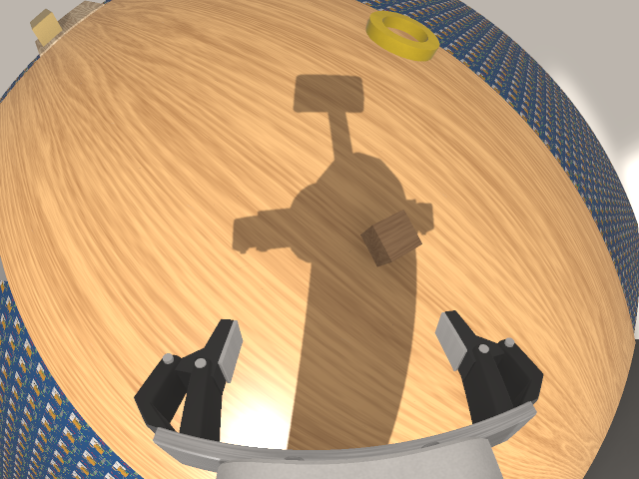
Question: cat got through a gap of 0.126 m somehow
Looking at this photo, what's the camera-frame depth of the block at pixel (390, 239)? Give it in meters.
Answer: 0.179 m

